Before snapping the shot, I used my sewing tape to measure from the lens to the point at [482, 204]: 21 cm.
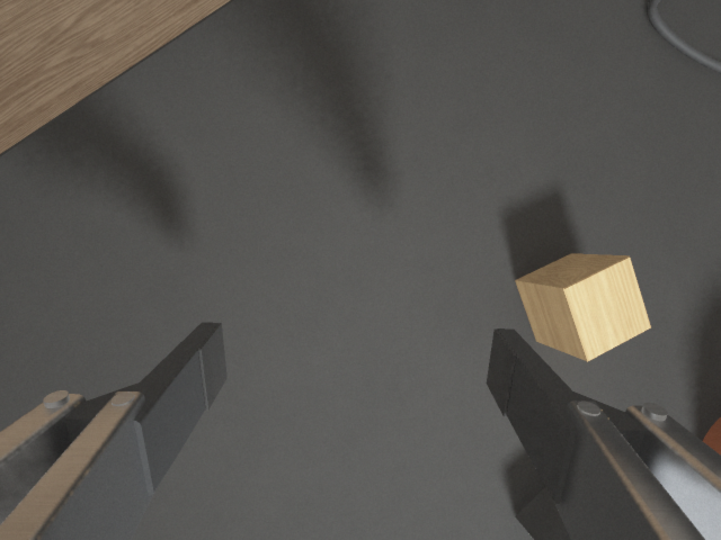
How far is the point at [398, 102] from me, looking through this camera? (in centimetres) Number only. 20
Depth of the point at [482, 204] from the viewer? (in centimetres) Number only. 21
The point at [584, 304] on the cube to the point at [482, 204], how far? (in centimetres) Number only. 7
